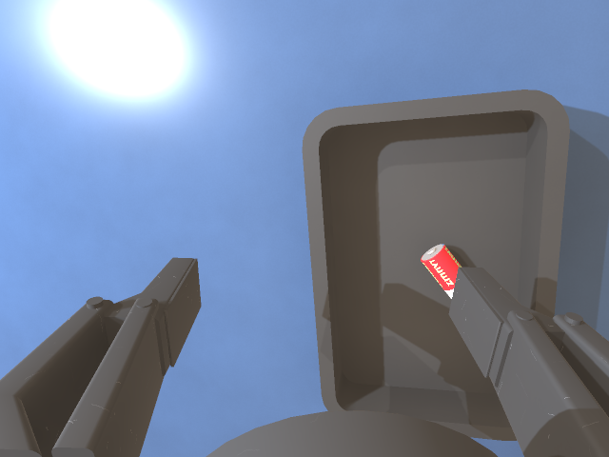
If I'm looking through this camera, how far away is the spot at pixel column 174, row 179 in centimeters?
23.5

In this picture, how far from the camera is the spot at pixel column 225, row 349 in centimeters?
25.8

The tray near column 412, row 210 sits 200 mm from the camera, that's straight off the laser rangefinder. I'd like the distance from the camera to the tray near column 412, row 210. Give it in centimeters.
20

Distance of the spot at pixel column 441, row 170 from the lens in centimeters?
19.2

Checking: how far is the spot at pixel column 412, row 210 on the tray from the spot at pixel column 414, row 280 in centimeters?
3.8

